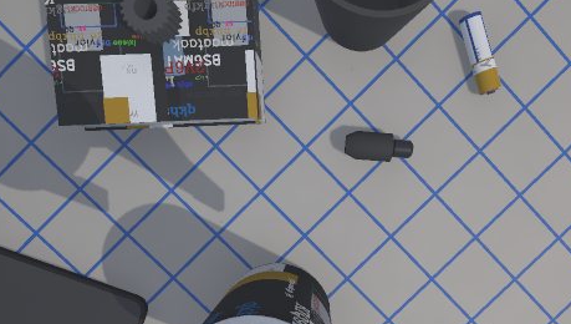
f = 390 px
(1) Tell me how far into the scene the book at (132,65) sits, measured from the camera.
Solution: ~25.2 cm
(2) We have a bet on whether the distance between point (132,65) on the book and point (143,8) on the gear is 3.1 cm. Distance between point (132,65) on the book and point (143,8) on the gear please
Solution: ~3.2 cm
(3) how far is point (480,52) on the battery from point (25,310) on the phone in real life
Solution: ~34.3 cm
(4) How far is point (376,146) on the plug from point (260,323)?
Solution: ~13.5 cm
